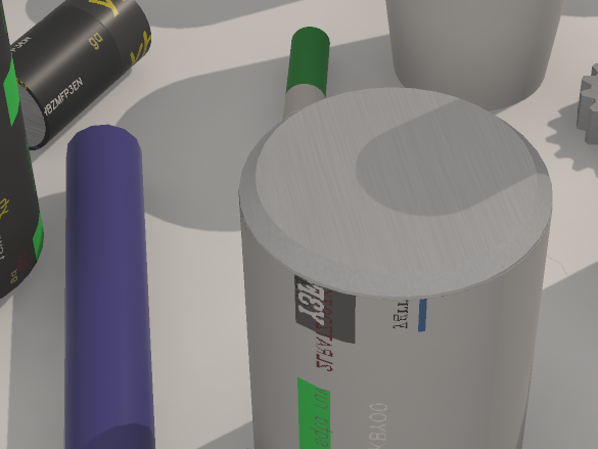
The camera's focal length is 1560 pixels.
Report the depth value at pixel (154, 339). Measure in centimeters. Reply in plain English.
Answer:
It's about 47.8 centimetres away.
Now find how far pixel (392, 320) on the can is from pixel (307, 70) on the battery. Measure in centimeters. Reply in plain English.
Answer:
That's roughly 22.4 centimetres.
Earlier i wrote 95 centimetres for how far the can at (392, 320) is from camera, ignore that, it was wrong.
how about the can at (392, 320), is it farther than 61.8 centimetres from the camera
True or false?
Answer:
false
